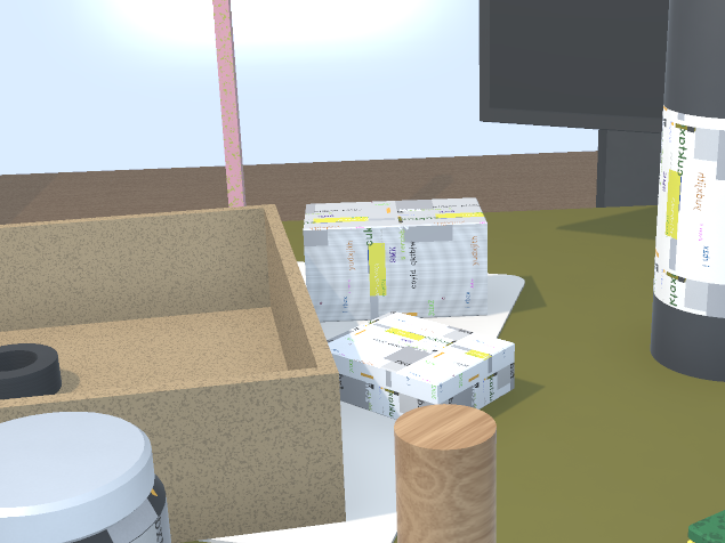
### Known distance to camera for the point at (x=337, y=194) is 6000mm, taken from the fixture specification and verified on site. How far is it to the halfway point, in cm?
300cm

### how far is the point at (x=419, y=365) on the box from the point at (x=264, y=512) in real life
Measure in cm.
18.5cm

